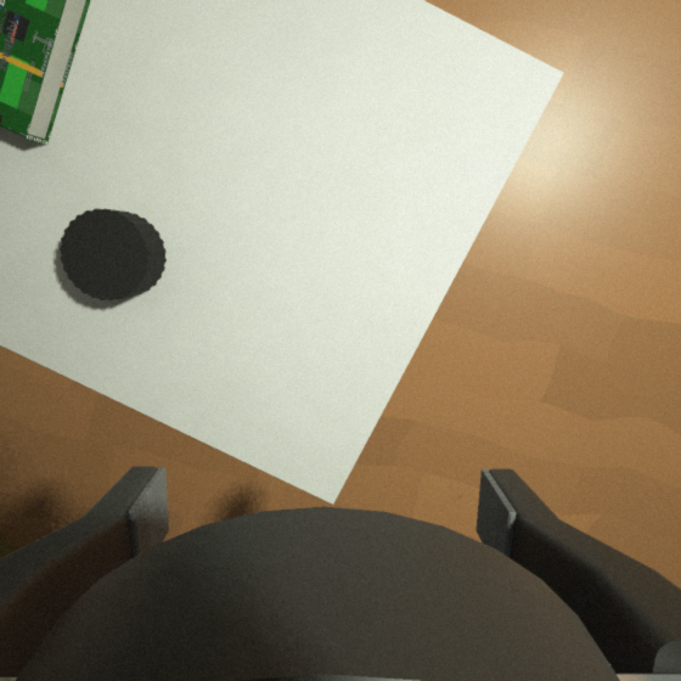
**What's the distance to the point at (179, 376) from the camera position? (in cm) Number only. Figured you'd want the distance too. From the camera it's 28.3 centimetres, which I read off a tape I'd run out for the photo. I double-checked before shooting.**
28.3

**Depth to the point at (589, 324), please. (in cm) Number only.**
26.5

